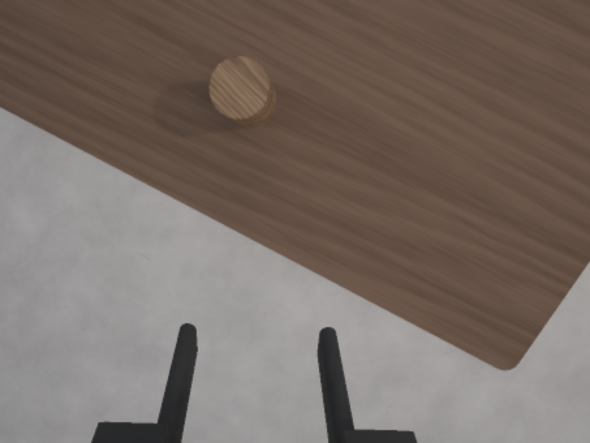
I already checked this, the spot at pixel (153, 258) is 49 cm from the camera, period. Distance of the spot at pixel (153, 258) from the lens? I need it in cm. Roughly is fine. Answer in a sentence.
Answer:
Along the camera's viewing axis, the spot at pixel (153, 258) is 49 cm out.
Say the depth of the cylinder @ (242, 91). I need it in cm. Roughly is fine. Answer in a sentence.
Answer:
The distance between the lens and the cylinder @ (242, 91) is 38 cm.
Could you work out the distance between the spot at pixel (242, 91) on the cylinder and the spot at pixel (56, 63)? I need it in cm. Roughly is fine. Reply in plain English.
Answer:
Straight-line distance, the spot at pixel (242, 91) on the cylinder to the spot at pixel (56, 63): 23 cm.
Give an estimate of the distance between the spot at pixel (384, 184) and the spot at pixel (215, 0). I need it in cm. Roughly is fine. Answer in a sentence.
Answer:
The straight-line distance between the spot at pixel (384, 184) and the spot at pixel (215, 0) is 24 cm.
